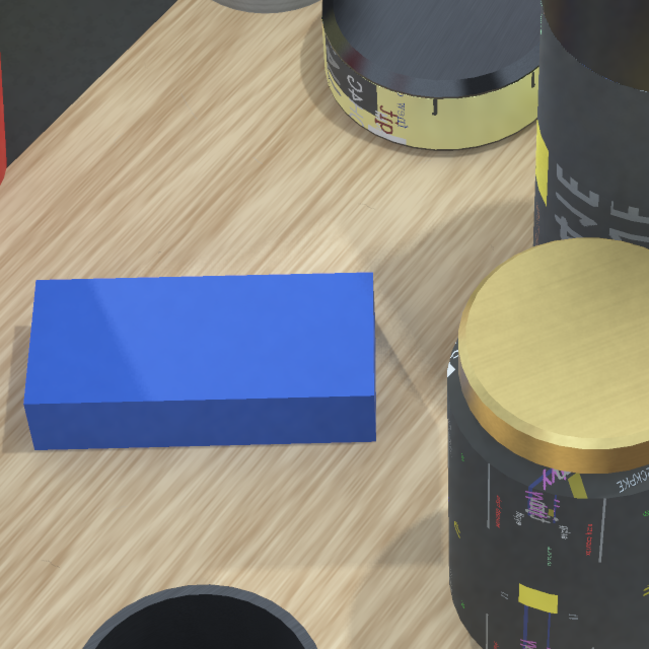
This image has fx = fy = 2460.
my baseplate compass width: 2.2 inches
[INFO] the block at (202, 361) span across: 2.2 inches
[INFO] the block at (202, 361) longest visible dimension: 4.2 inches
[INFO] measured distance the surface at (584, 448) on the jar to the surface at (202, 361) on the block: 7.1 inches
